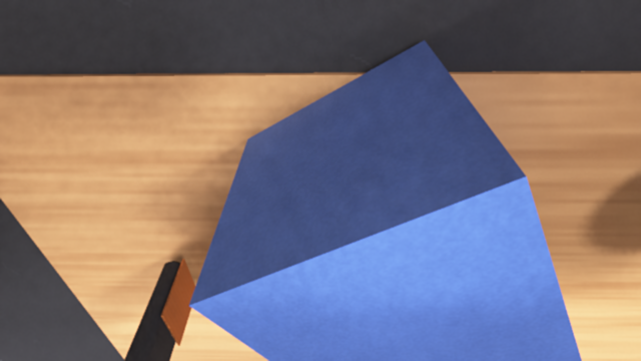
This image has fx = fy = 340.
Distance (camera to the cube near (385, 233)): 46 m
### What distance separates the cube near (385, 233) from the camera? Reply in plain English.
About 46 millimetres, going by the photo. Is 46 m a typo?

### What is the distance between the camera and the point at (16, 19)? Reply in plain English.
82 millimetres, roughly.

